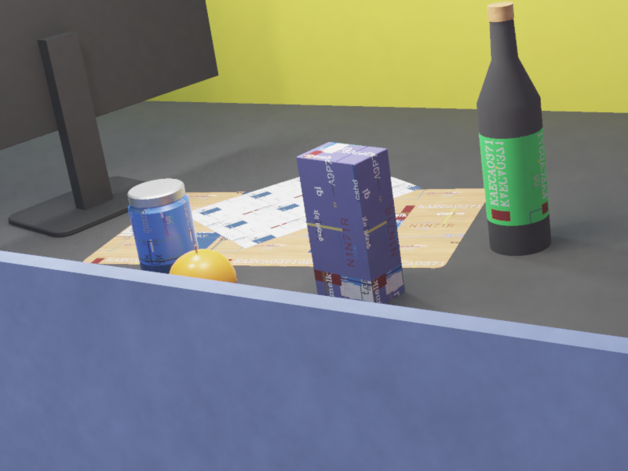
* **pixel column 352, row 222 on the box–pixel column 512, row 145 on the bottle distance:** 0.22 m.
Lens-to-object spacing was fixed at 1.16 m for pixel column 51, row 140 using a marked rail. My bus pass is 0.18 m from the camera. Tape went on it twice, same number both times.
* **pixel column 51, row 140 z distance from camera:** 1.16 m.
